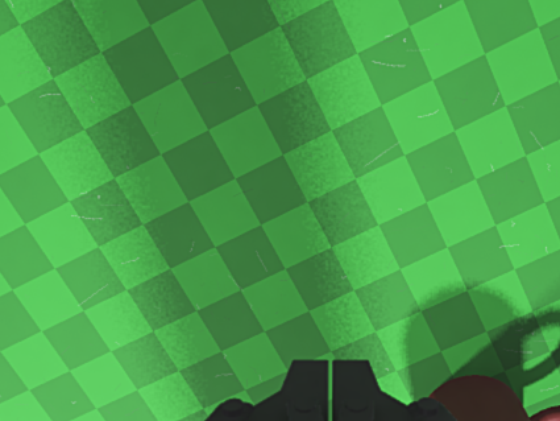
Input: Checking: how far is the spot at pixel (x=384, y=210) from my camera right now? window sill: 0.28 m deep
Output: 0.31 m.
